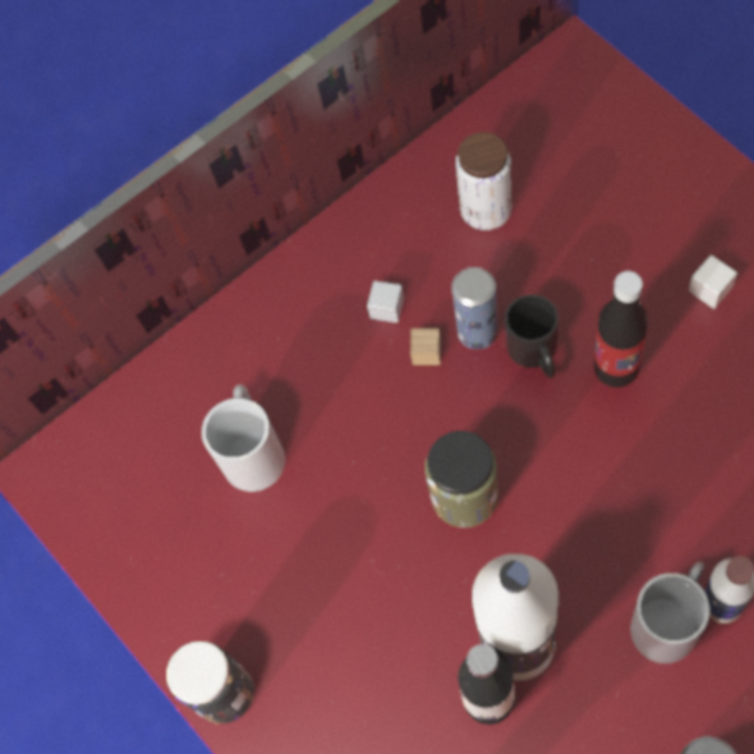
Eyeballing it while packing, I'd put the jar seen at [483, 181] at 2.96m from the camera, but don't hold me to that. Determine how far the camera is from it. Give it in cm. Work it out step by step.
True span ≈ 6.6 cm
Endpoints: (459, 181), (510, 181)
Apparent span = 510 - 459 = 51 px
Focal length ≈ 1280 px
Depth = focal length · true span / apparent span = 1280 · 6.6 / 51 = 165.6 cm
